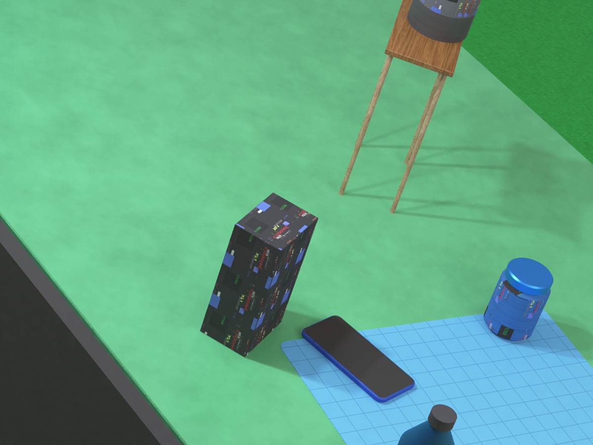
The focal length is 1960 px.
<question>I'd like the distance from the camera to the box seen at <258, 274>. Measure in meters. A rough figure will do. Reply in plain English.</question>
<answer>About 2.4 m from the camera.</answer>
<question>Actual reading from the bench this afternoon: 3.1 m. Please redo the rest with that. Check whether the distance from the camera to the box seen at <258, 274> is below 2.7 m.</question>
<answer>nope</answer>
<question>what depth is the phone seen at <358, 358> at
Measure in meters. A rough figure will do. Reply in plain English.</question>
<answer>The depth is 3.2 m.</answer>
